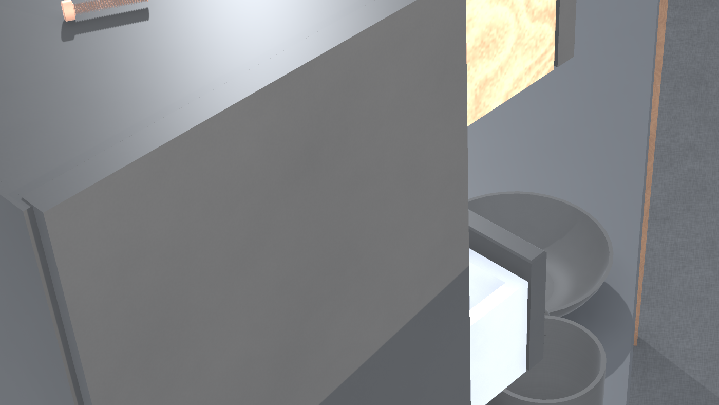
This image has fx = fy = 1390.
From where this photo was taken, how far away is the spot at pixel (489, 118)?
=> 127.3 cm
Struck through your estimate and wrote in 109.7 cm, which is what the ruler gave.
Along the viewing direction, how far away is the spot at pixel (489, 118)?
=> 109.7 cm
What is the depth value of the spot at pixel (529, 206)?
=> 96.5 cm
